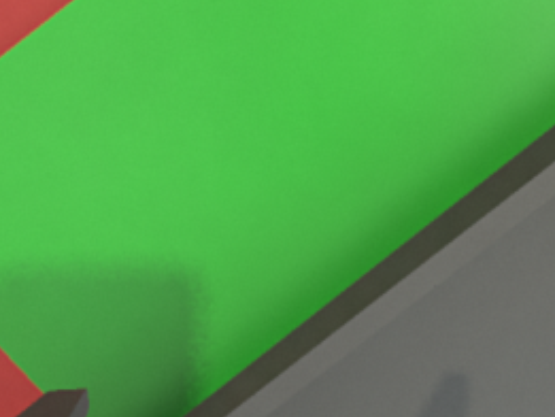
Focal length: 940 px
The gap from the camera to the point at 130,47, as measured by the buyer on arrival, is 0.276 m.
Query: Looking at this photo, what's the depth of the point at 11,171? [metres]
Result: 0.292 m
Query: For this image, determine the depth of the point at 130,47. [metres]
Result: 0.276 m
